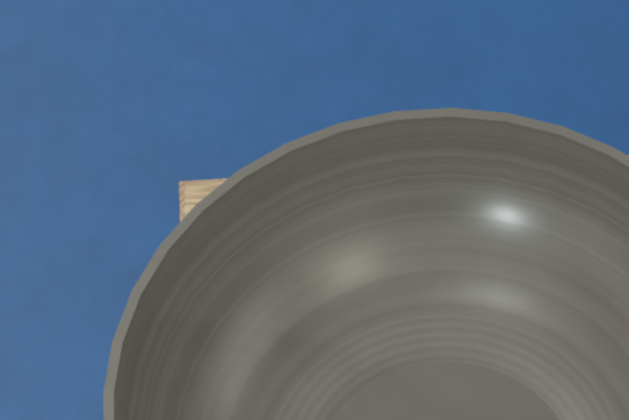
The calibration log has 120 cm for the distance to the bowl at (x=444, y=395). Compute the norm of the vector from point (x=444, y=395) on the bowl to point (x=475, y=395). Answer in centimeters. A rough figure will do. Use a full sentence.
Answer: Going straight from point (x=444, y=395) on the bowl to point (x=475, y=395) covers 1 cm.
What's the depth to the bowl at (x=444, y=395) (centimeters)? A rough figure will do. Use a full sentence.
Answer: The bowl at (x=444, y=395) sits 120 cm from the camera.
